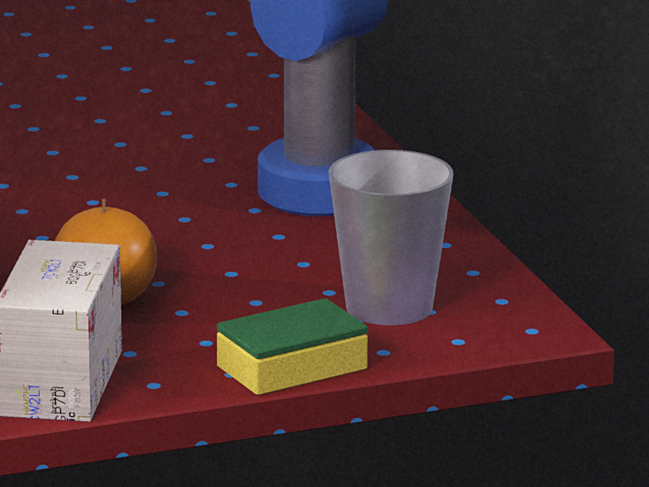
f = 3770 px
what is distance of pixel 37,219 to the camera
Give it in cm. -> about 291cm
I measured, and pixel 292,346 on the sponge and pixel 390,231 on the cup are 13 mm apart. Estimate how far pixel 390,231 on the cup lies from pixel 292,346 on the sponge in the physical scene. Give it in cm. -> Roughly 13cm. The 13 mm figure must have the wrong number or unit.
